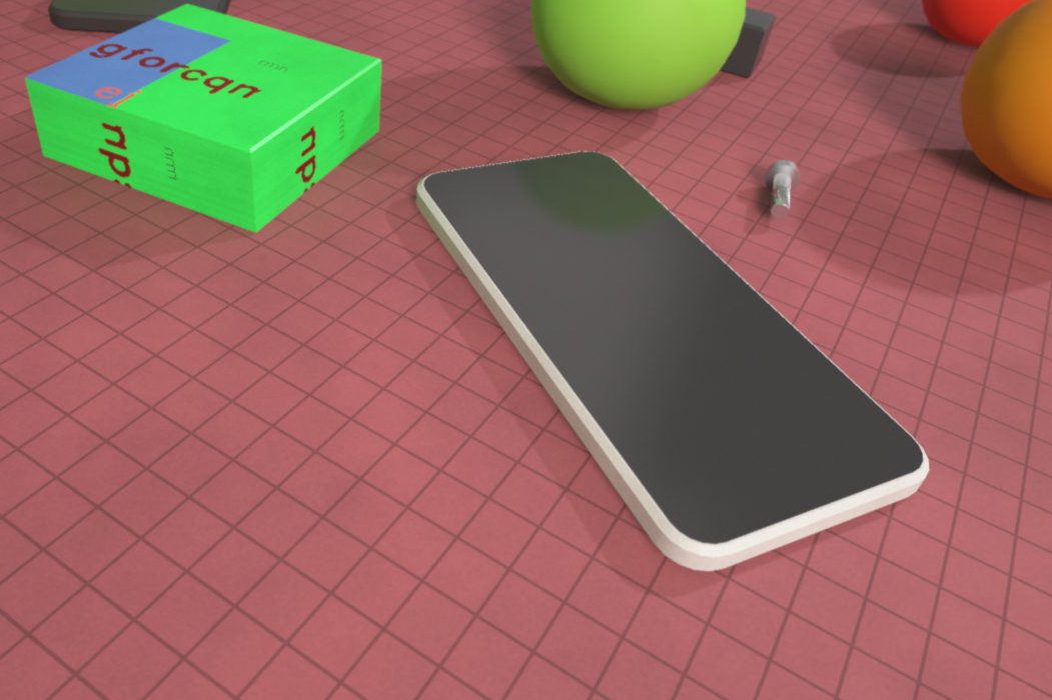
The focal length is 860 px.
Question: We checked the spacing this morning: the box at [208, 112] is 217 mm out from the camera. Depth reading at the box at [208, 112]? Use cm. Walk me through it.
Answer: Distance from the camera ≈ 21.7 cm (as stated)
There's nothing to calculate: the depth is 21.7 cm.
